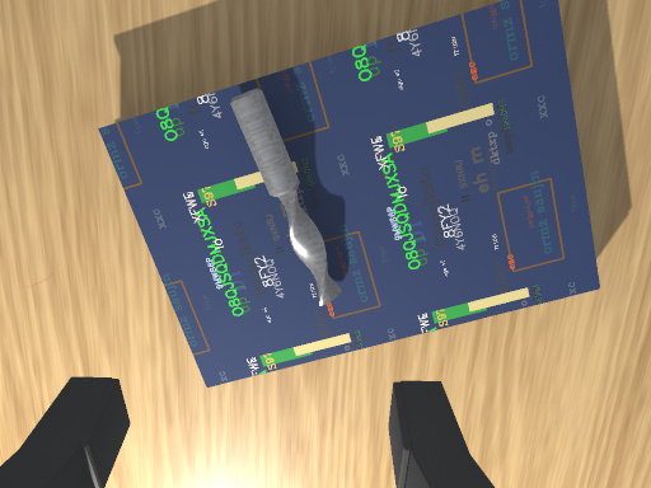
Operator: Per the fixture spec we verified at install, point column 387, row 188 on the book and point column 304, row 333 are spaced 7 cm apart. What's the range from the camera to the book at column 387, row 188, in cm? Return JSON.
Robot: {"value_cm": 19.6}
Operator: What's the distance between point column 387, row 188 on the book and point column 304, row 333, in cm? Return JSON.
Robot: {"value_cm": 7}
